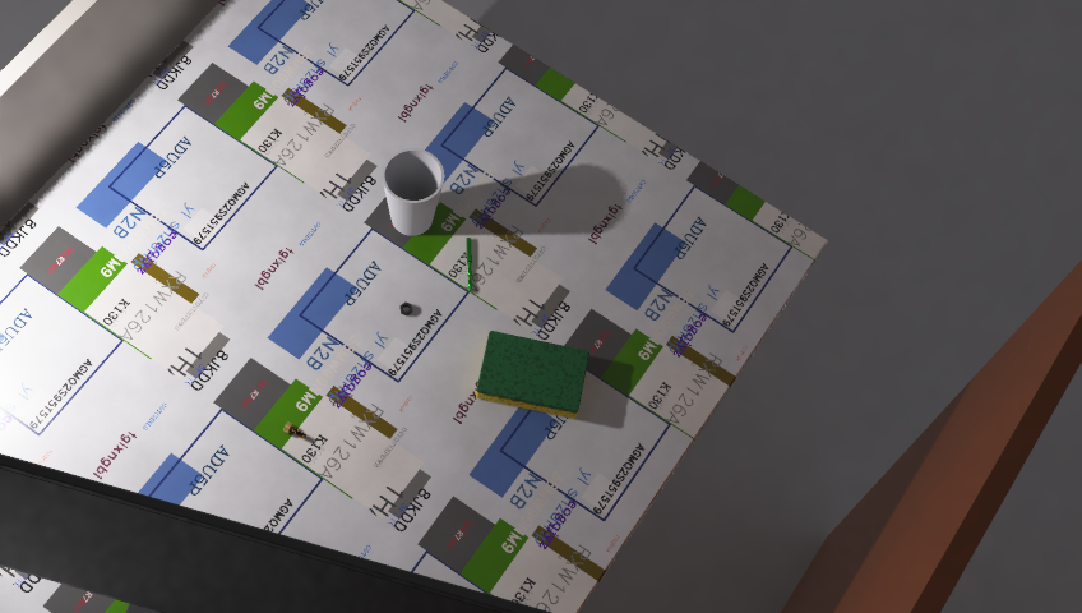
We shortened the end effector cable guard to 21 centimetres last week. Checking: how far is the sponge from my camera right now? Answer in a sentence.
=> The distance from the camera to the sponge is 171 centimetres.
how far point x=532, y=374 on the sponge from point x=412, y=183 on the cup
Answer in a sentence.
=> Taking depth into account, point x=532, y=374 on the sponge and point x=412, y=183 on the cup are 26 centimetres apart.
